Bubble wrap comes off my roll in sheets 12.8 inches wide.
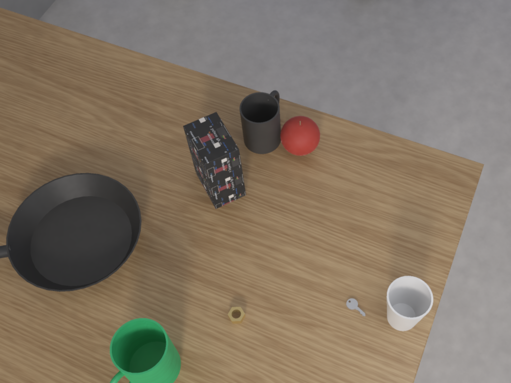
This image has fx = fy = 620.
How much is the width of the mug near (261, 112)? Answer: 2.9 inches
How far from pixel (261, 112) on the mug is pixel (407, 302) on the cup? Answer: 18.7 inches
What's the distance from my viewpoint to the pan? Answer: 45.5 inches
